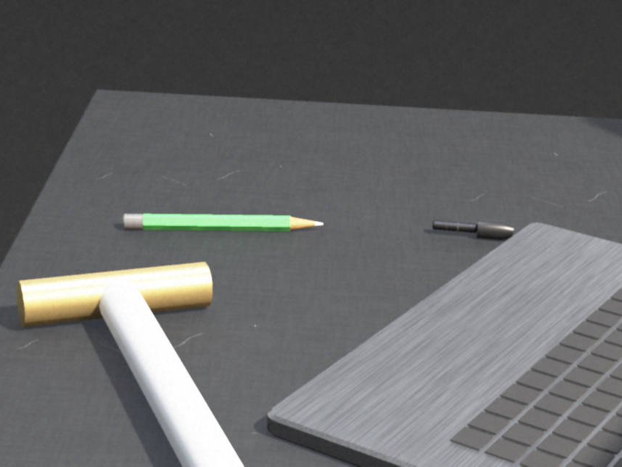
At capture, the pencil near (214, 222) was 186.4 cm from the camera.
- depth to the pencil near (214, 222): 186.4 cm
